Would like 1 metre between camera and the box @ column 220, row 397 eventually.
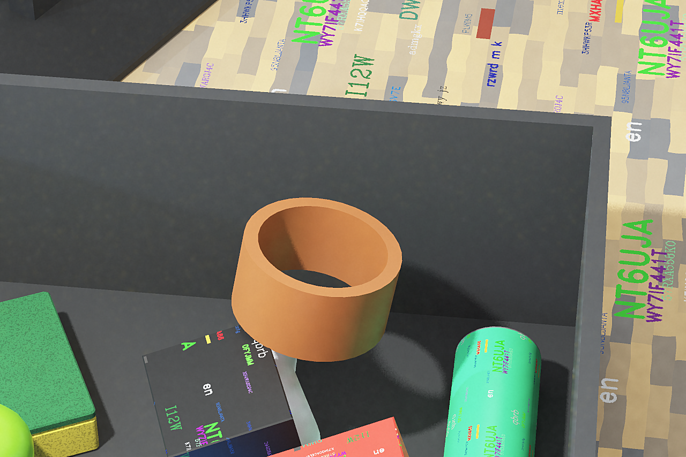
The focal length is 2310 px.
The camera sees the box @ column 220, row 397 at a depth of 1.3 metres.
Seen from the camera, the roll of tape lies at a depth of 1.3 metres.
